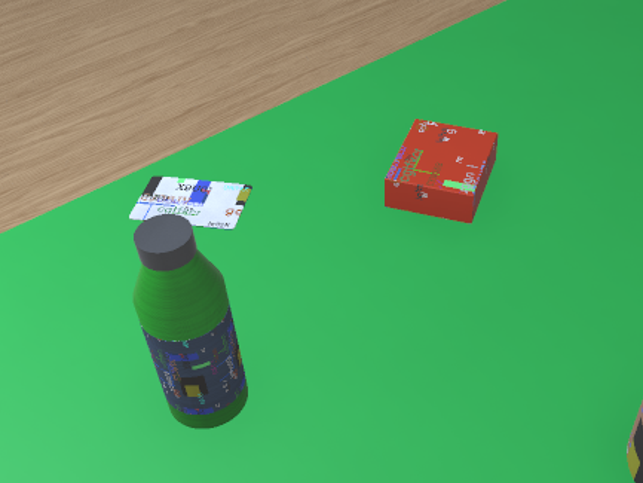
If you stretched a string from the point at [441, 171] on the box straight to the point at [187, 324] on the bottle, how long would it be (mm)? 267
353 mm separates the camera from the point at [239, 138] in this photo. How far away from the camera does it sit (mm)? 353
